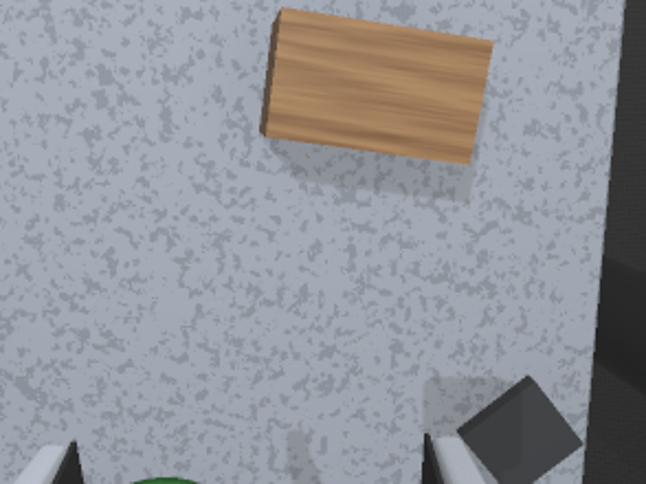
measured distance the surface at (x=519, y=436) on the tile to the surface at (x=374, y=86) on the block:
197 millimetres
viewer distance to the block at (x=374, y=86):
275 millimetres
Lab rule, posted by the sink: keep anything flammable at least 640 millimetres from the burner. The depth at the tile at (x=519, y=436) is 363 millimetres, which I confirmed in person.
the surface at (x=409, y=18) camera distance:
328 millimetres
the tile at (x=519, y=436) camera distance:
363 millimetres
